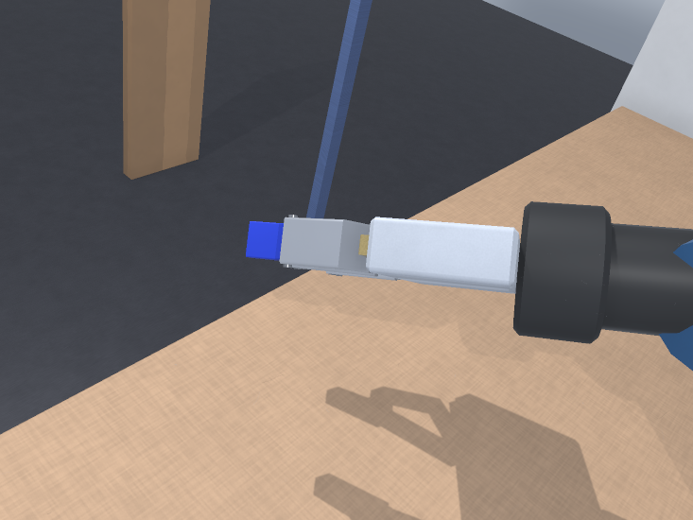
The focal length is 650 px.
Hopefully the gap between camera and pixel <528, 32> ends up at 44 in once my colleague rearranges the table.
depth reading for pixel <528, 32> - 173 in.
